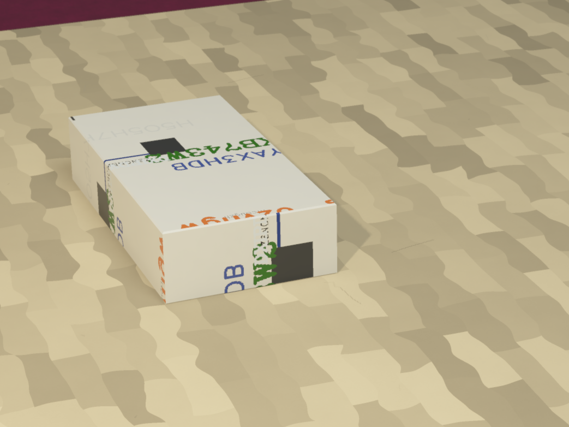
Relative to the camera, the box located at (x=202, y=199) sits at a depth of 90 centimeters.
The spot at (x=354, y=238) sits 94.5 centimeters from the camera.
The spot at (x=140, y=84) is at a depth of 116.9 centimeters.
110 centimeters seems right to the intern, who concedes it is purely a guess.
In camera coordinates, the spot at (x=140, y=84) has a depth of 116.9 centimeters.
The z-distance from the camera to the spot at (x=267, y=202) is 89.4 centimeters.
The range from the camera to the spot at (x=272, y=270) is 89.2 centimeters.
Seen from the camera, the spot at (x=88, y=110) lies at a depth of 112.7 centimeters.
